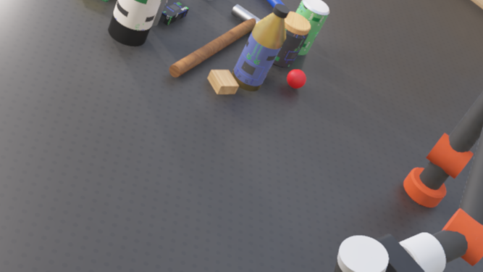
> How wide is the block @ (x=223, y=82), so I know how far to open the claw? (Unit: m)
0.05 m
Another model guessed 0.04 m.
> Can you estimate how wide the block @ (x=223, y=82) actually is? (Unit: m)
0.05 m
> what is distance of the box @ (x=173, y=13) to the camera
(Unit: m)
1.45 m
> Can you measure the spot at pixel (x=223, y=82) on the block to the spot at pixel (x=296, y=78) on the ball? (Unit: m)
0.18 m
